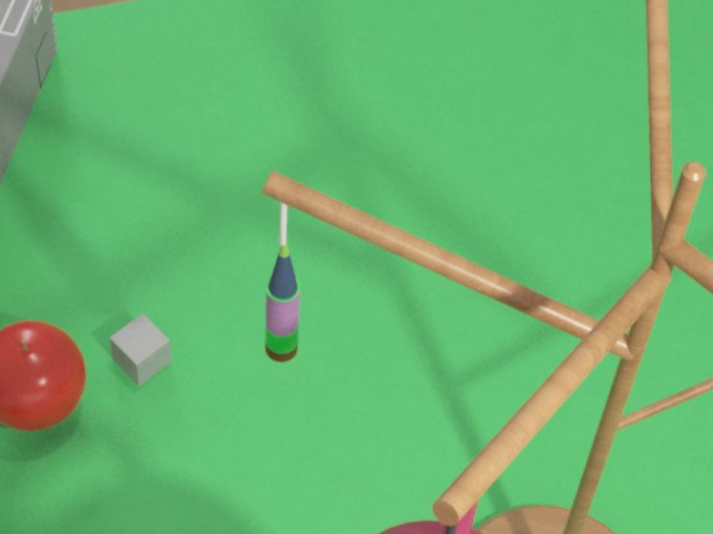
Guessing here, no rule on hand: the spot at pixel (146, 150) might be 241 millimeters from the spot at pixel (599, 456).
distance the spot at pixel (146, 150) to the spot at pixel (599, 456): 449 millimeters.
